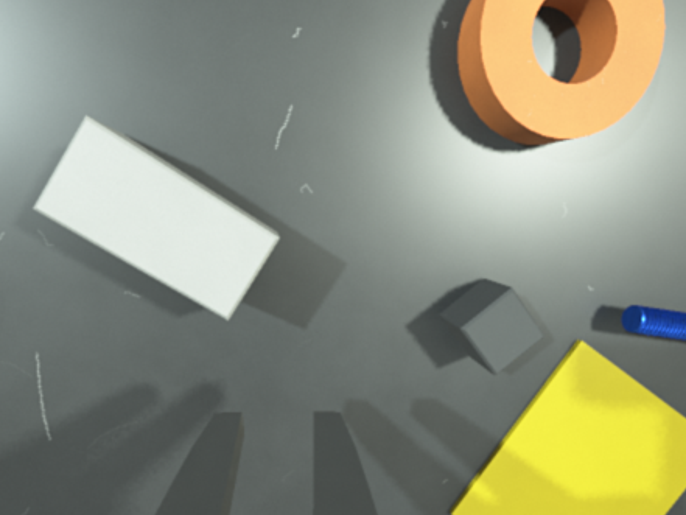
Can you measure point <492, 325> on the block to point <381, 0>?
~124 mm.
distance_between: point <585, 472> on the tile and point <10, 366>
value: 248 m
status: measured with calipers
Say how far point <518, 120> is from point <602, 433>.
~146 mm.
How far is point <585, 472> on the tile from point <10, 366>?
I think there's been a mix-up: it looks like 248 mm, not 248 m.
